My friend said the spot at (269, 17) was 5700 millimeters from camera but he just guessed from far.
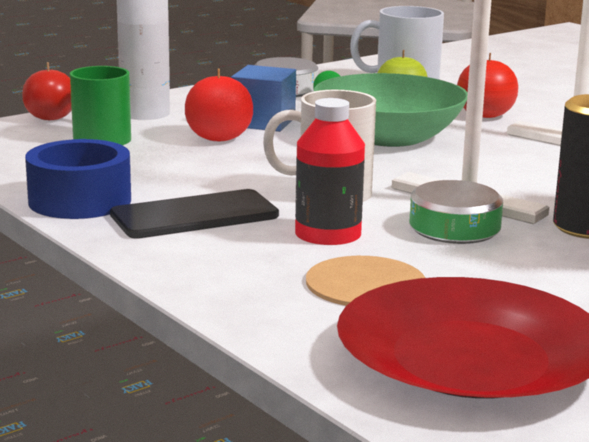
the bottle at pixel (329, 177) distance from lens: 1059 millimeters
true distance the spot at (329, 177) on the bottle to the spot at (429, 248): 111 millimeters
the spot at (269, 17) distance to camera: 5371 millimeters
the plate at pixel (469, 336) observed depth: 905 millimeters
